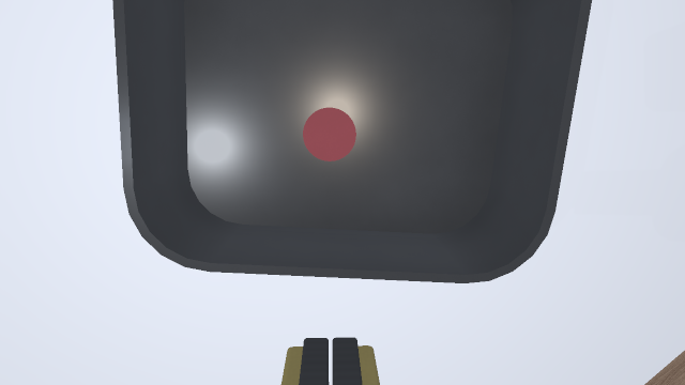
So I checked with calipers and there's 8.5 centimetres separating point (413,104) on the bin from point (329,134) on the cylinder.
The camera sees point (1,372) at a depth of 35.3 centimetres.
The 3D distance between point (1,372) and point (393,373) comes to 36.5 centimetres.
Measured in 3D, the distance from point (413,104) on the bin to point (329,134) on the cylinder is 8.5 centimetres.
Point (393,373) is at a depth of 36.1 centimetres.
